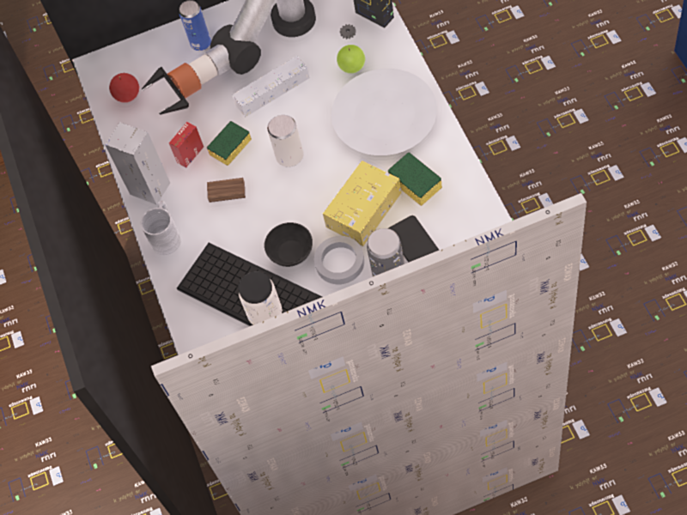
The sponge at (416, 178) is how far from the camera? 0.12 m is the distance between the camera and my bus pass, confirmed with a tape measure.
2.76 m
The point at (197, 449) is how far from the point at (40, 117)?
1.09 m
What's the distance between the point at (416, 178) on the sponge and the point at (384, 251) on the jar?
0.27 m
